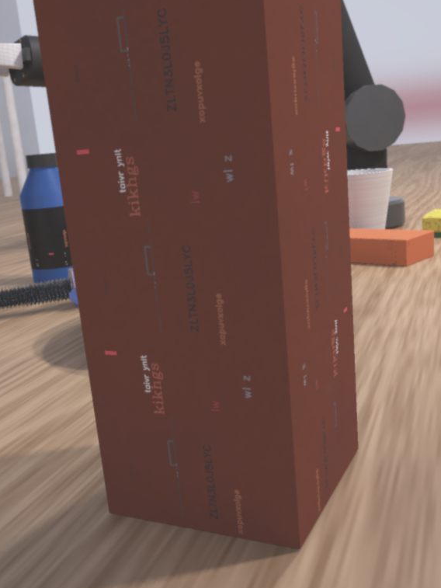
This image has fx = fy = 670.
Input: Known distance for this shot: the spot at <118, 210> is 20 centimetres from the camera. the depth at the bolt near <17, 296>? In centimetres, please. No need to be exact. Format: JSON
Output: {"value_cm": 54}
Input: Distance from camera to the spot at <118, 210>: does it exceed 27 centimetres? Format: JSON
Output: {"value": false}
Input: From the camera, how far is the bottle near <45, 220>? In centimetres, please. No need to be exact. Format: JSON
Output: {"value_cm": 66}
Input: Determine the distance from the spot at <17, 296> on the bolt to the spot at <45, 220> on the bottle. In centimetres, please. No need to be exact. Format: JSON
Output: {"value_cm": 14}
